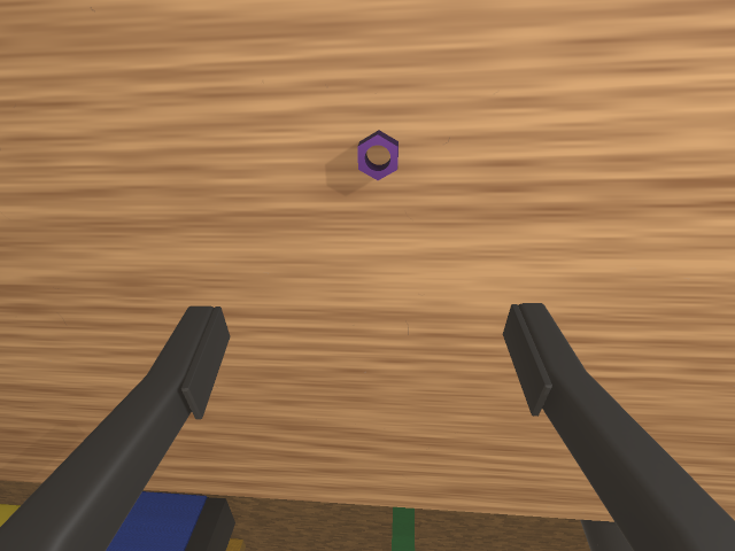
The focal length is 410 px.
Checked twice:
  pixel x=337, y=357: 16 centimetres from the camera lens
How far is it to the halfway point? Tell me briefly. It works out to 8 centimetres.
